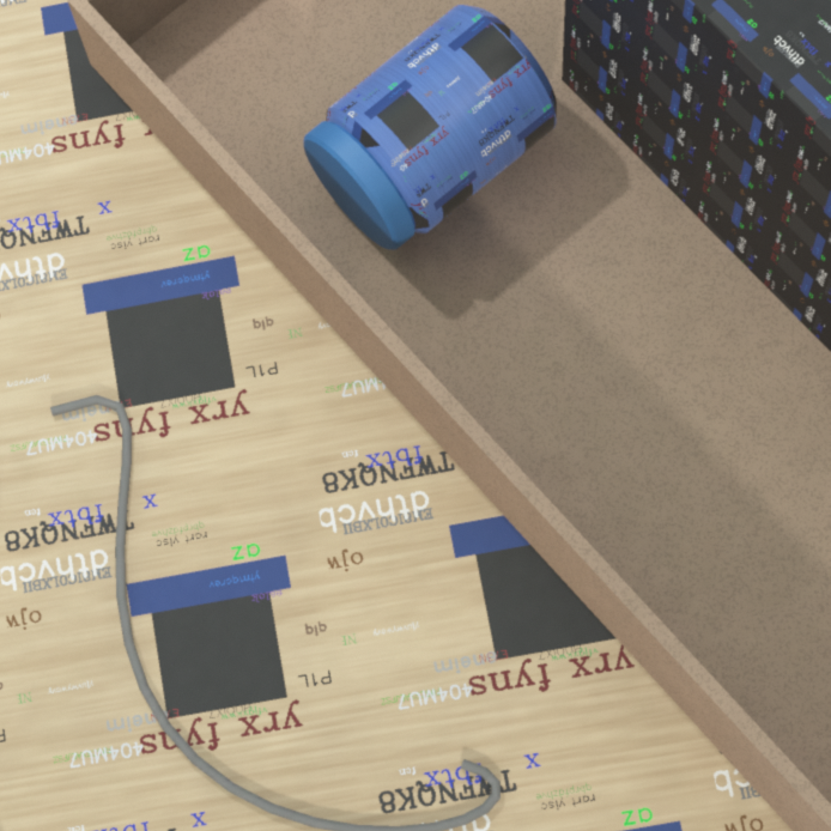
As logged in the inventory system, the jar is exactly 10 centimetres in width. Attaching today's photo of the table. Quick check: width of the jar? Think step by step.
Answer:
Actual span ≈ 10.0 cm (your figure)
No estimate is needed, so the answer is 10.0 cm.
